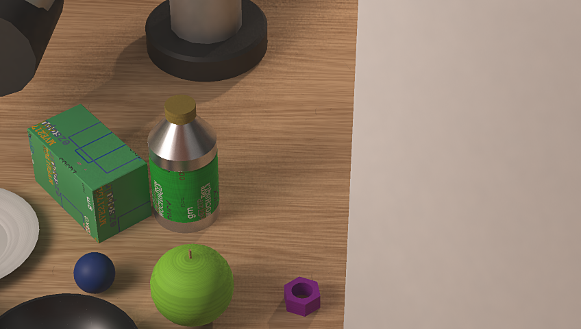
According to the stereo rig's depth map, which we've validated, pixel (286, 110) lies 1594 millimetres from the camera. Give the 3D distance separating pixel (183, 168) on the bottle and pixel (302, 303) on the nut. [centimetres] about 18.4 cm
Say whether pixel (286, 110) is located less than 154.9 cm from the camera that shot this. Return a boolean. false
